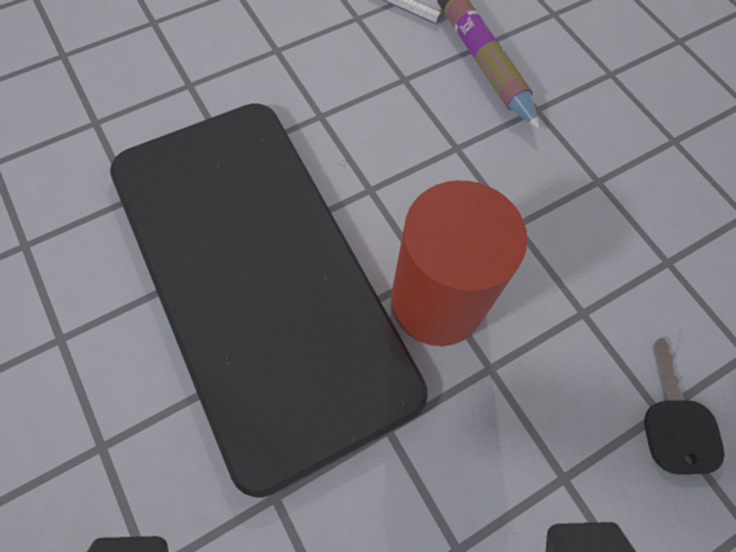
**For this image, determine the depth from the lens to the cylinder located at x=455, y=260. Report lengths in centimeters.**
about 16.4 centimeters

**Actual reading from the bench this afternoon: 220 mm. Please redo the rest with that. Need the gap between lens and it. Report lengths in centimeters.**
22 centimeters

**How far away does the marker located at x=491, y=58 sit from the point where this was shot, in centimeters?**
about 34.4 centimeters

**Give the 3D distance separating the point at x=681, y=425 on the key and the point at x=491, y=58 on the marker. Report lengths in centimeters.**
about 23.2 centimeters

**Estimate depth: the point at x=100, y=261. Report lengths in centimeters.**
about 29.9 centimeters

